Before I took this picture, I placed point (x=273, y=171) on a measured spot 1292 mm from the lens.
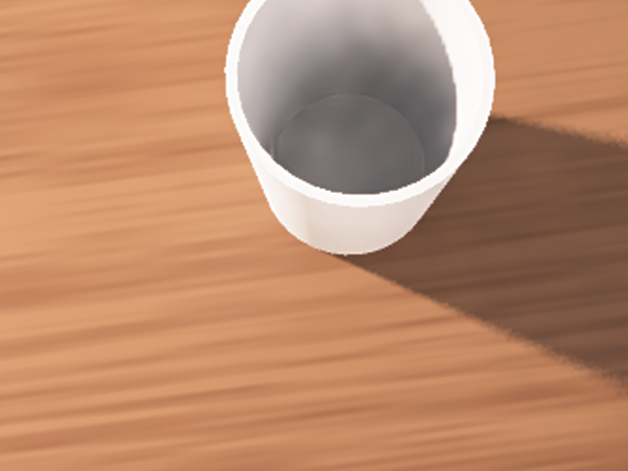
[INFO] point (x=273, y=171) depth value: 1292 mm
